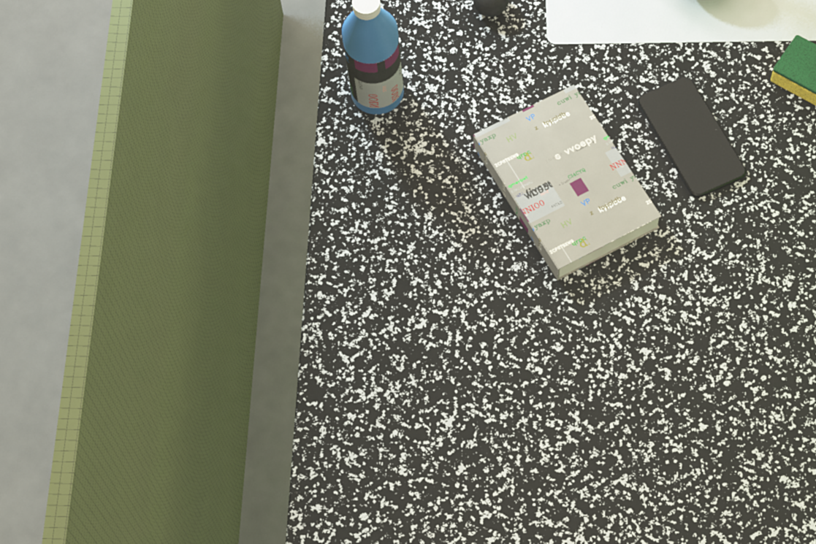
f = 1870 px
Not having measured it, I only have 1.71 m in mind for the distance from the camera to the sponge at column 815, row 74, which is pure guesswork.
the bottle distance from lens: 2.07 m
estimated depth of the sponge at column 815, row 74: 2.16 m
